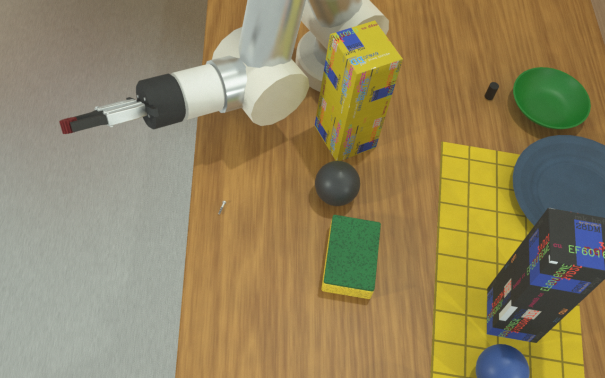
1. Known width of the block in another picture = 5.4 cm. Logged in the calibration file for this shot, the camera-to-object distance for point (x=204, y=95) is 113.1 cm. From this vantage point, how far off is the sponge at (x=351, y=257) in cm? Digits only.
115.1
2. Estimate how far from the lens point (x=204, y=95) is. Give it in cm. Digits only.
113.1
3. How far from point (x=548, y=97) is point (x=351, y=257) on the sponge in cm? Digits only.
56.7
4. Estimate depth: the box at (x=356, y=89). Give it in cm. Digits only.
112.2
